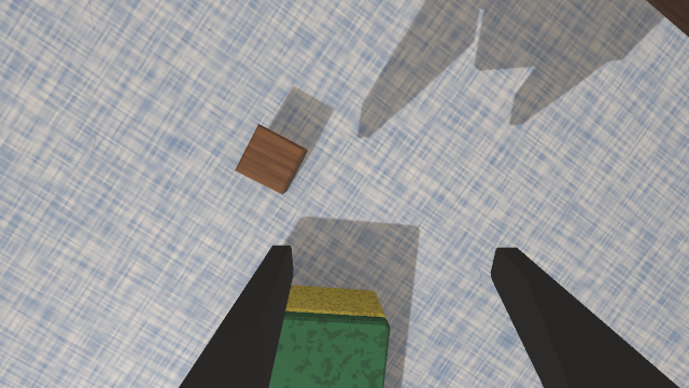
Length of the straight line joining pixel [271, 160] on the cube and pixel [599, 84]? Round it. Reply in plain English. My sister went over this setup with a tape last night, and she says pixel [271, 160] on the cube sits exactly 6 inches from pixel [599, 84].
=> You said it's 6 inches.
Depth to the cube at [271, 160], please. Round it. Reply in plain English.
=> 5 inches from the camera.
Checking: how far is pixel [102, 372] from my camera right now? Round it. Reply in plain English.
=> Depth: 6 inches.
